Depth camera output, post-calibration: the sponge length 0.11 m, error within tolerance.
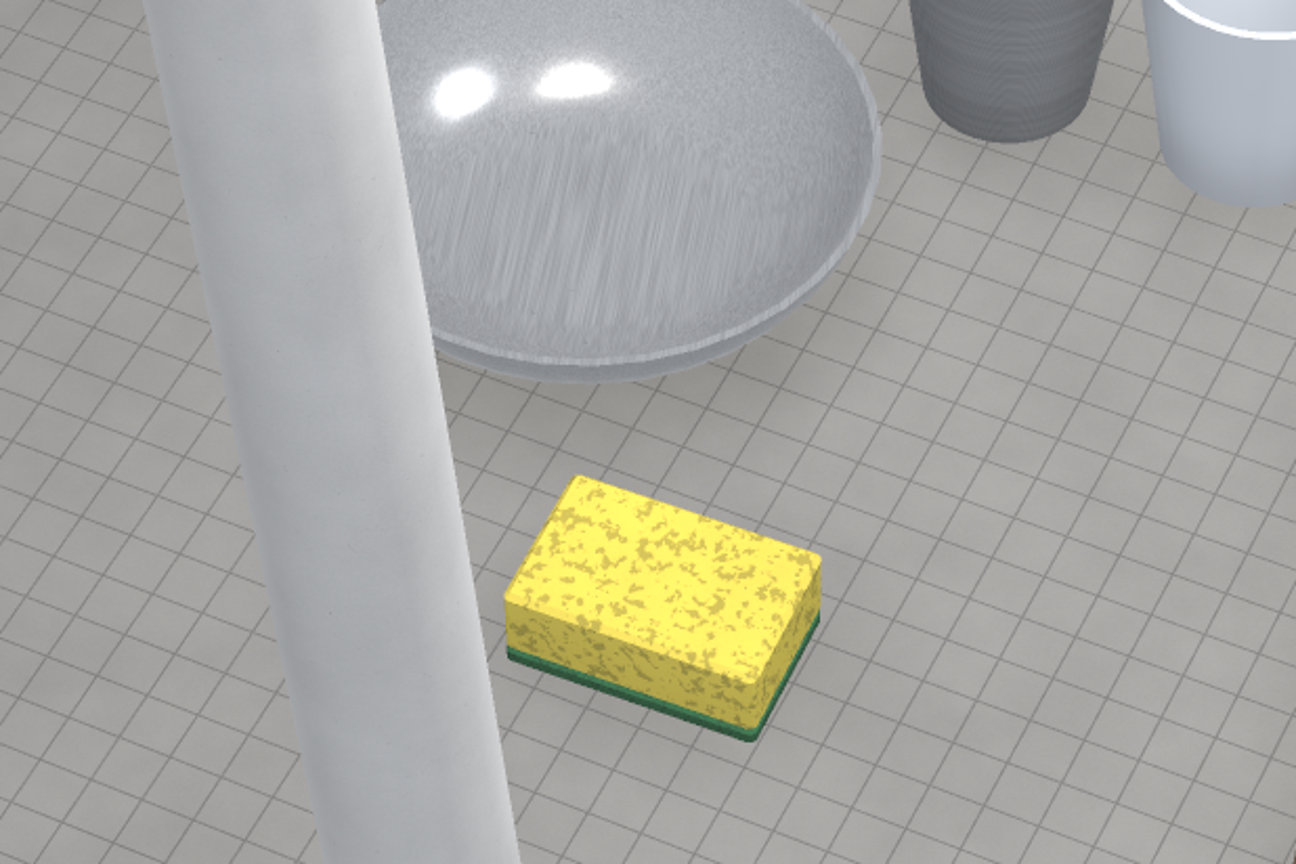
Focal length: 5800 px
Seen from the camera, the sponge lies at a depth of 2.18 m.
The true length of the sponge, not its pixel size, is 0.11 m.
